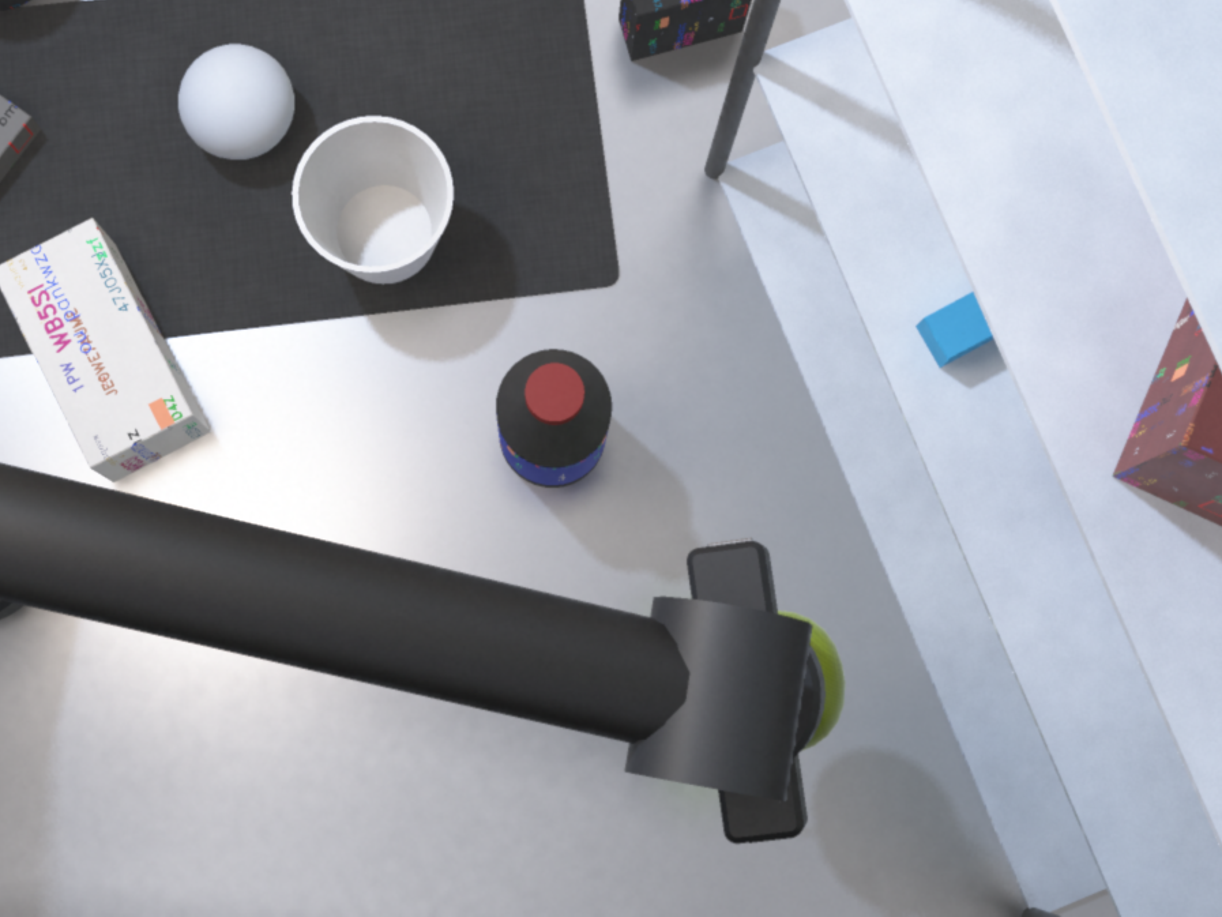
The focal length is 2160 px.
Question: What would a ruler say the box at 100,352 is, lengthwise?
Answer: close to 0.135 meters

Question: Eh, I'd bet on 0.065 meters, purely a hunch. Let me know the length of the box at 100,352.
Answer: Probably 0.135 meters.

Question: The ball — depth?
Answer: Looks like 1.221 meters.

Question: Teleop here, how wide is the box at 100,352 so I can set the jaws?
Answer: The box at 100,352: about 0.067 meters.

